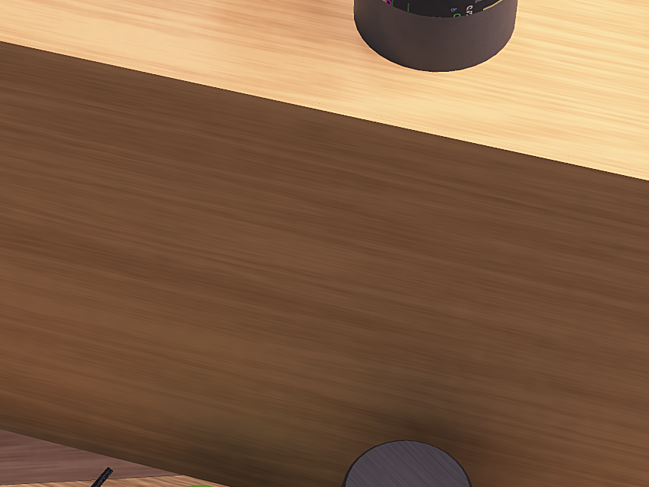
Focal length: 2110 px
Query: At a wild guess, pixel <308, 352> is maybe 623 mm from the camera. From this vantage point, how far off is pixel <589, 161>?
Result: Close to 1079 mm.
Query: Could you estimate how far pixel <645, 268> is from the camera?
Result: Maybe 1123 mm.
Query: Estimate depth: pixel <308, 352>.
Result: The camera is 1261 mm from pixel <308, 352>.
